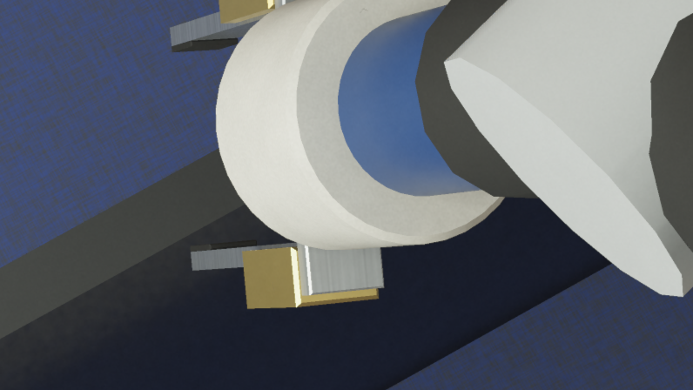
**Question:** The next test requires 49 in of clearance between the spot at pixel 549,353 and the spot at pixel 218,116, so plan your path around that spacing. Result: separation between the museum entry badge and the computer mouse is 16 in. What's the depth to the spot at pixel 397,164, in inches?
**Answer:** About 22.6 in

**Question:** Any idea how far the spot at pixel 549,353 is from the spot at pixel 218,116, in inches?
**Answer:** About 46.9 in

